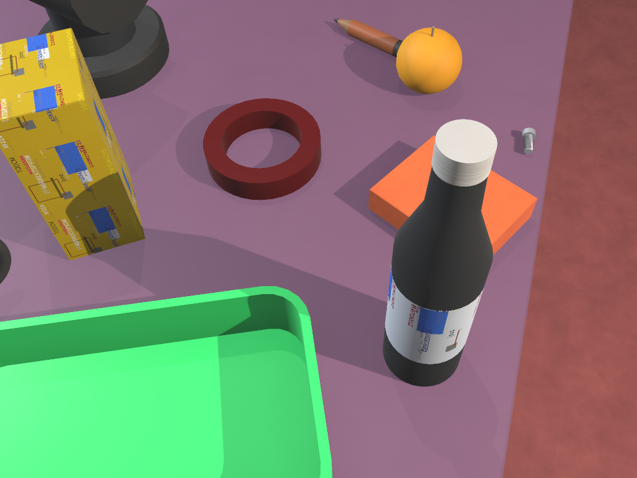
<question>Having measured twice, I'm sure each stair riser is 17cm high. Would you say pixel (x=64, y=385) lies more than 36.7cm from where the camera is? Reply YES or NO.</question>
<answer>YES.</answer>
